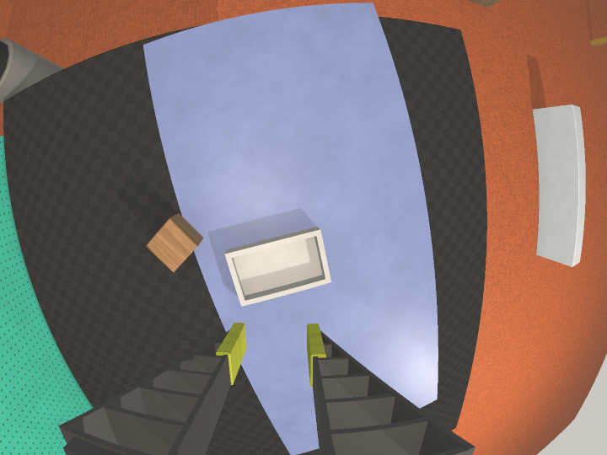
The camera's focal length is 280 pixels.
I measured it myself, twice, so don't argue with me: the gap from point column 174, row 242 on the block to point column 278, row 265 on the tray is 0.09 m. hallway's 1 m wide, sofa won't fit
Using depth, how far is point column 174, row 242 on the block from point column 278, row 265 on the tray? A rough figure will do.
0.09 m

